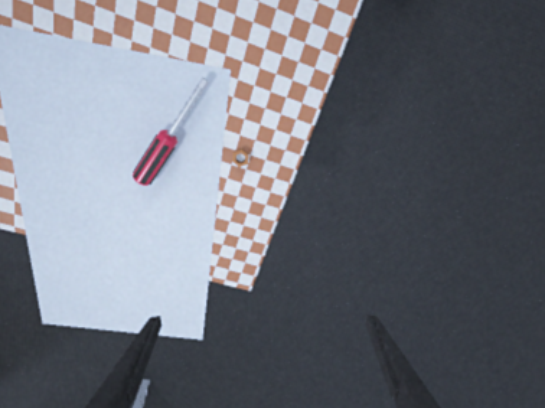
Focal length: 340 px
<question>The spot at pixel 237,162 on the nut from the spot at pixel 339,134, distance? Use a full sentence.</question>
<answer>The spot at pixel 237,162 on the nut and the spot at pixel 339,134 are 0.759 meters apart.</answer>
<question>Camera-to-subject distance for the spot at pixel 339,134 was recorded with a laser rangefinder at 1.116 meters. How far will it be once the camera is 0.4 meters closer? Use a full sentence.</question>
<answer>That would be 0.716 meters.</answer>
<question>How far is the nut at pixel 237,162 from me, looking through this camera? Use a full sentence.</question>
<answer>The distance from the camera to the nut at pixel 237,162 is 0.425 meters.</answer>
